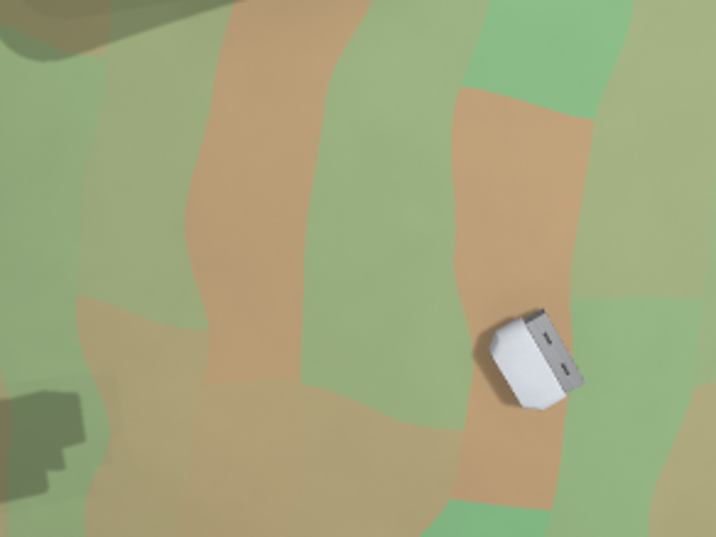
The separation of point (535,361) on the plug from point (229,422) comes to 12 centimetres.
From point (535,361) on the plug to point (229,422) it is 12 centimetres.
